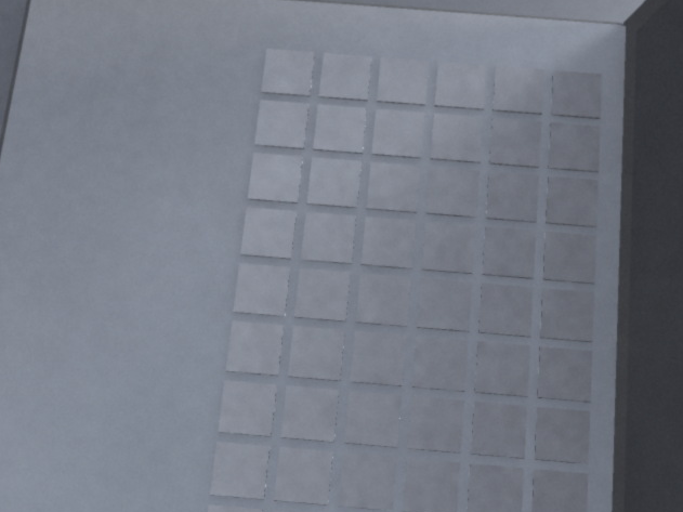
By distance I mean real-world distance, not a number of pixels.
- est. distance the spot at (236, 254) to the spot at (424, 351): 7 cm.
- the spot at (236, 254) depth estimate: 45 cm.
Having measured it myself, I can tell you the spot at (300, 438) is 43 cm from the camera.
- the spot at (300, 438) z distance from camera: 43 cm.
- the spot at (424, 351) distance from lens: 44 cm.
